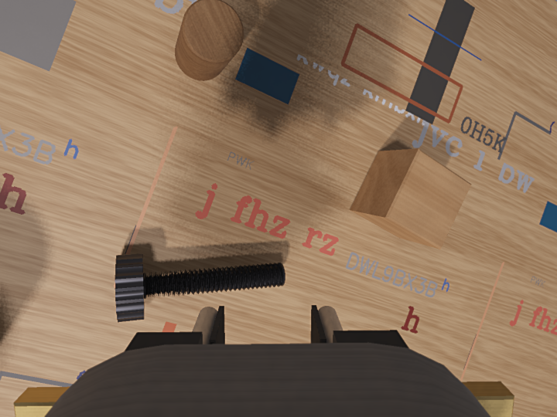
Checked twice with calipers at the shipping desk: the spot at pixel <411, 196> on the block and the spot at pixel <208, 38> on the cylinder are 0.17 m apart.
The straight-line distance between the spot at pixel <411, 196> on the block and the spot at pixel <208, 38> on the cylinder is 0.17 m.
